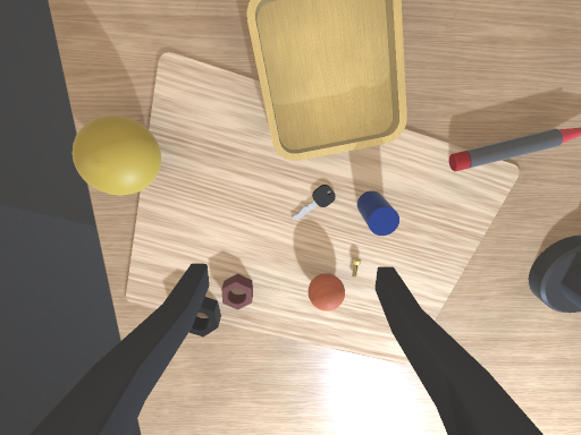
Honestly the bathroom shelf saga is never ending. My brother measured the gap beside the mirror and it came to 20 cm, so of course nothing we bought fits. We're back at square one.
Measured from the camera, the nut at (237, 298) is 37 cm away.
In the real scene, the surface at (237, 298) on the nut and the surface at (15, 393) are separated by 187 cm, point to point.
